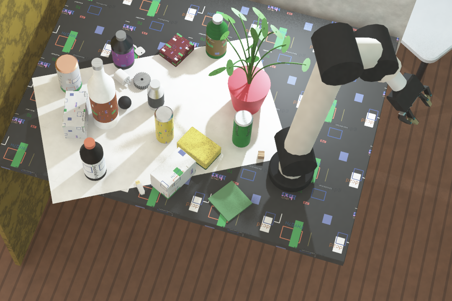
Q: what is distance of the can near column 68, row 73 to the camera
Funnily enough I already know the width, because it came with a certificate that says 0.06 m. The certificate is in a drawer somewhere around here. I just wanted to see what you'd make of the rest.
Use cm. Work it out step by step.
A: Actual size ≈ 6.0 cm, as given
Edges: (57, 75), (79, 70)
Apparent size = √((79 - 57)² + (75 - 70)²) = 23 px
Focal length ≈ 890 px
Distance from the camera = focal length · actual size / apparent size = 890 · 6.0 / 23 = 232.2 cm
